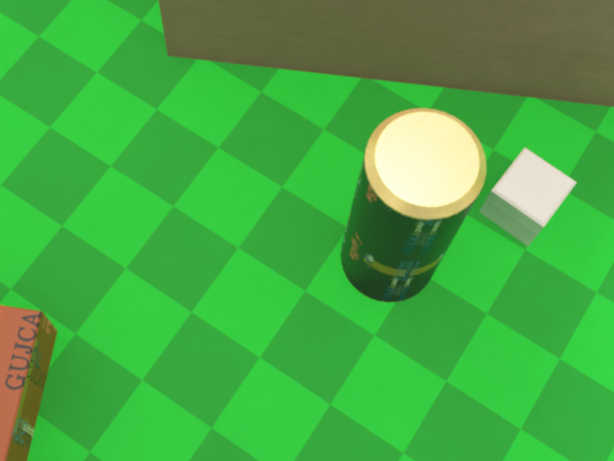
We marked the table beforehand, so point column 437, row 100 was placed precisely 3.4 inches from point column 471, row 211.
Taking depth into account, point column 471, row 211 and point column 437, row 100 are 3.4 inches apart.
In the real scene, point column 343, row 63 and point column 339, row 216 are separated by 4.3 inches, point to point.
